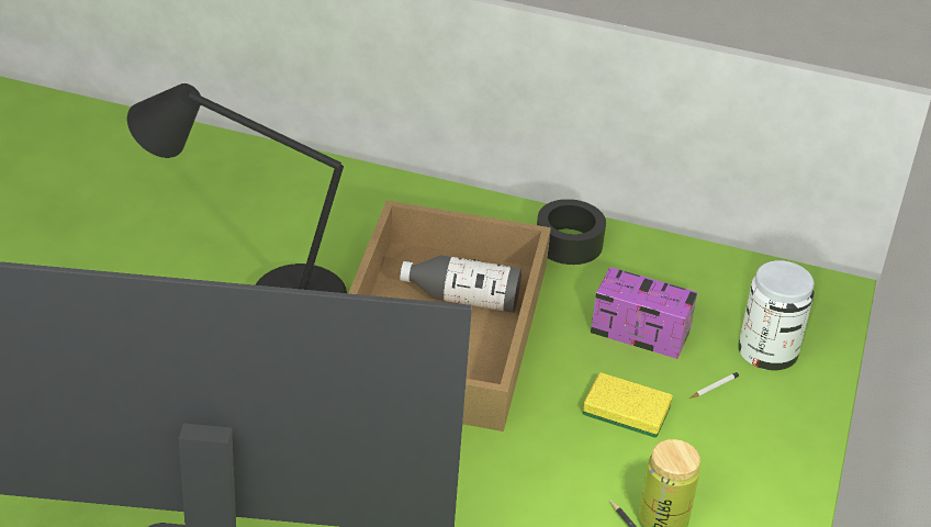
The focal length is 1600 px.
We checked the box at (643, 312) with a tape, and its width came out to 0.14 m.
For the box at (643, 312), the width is 0.14 m.
